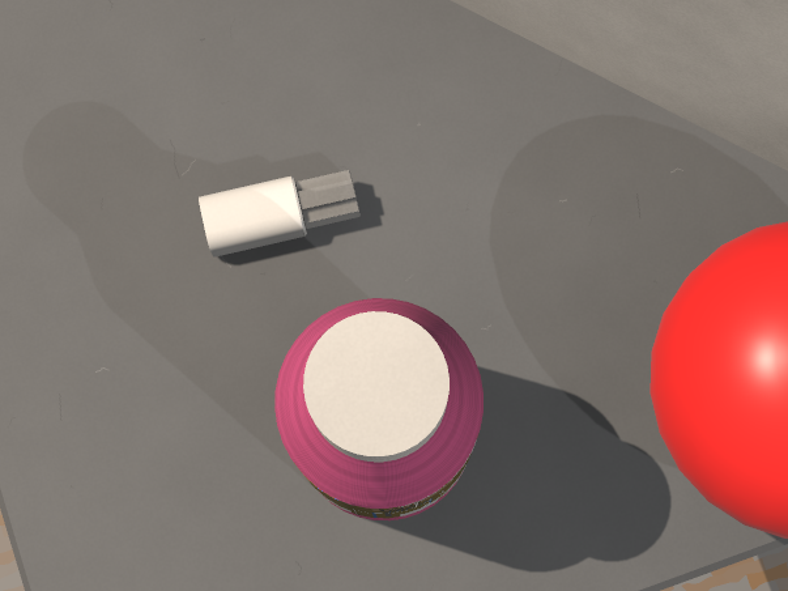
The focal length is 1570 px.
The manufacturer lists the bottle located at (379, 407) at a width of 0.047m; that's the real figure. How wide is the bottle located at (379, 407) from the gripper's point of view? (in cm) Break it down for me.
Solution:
Physical span = 4.7 cm (from the question)
Answer: 4.7 cm
